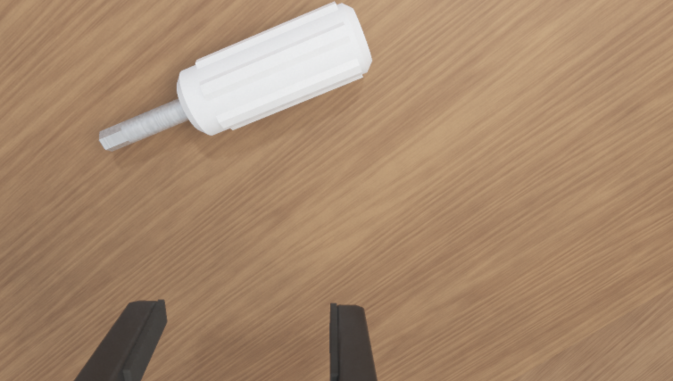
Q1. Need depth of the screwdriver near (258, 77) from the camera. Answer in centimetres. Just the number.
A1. 16.9

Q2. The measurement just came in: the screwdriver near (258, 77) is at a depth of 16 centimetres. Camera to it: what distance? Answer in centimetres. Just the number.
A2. 16

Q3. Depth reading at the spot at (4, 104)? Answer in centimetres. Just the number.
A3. 18.4

